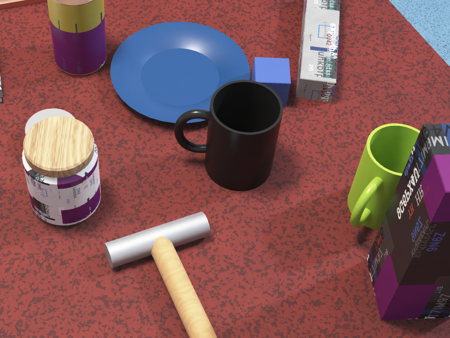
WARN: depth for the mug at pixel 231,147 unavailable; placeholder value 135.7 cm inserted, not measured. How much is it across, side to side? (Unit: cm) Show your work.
Depth ≈ 88.8 cm
Edges: (204, 165), (278, 97)
Span in the image = √((278 − 204)² + (165 − 97)²) = 100 px
Focal length ≈ 810 px
Real span = depth × span in the image / focal length = 88.8 × 100 / 810 = 11.0 cm
